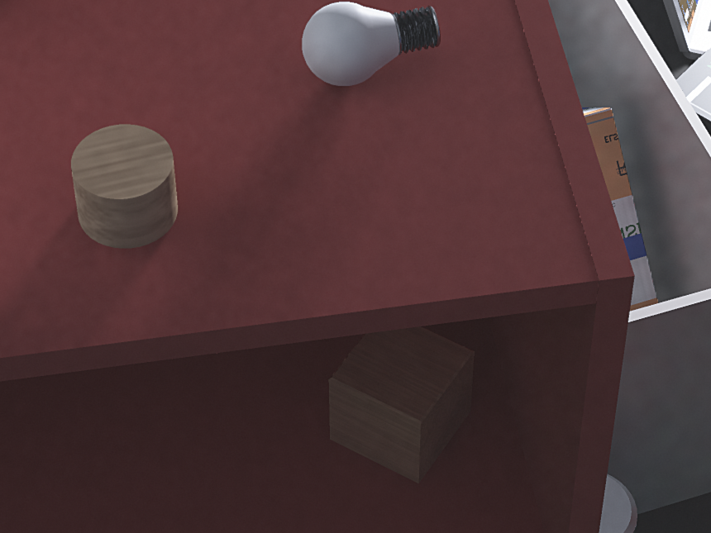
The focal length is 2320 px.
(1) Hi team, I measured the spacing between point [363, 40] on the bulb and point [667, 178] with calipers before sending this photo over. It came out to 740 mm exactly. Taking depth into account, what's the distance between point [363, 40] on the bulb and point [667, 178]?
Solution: 740 mm
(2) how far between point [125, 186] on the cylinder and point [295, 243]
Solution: 69 mm
